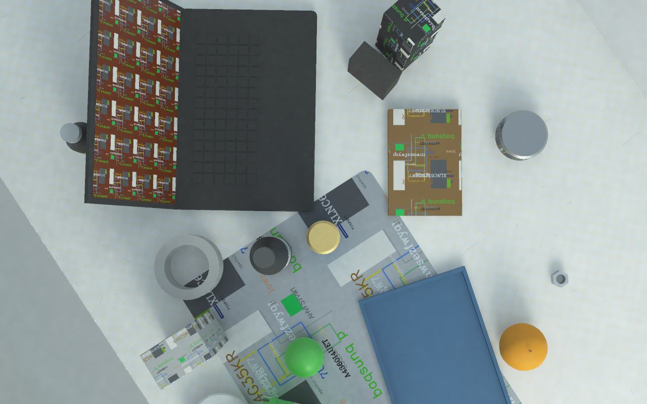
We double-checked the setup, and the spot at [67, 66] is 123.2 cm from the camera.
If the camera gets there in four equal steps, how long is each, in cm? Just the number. 30.8
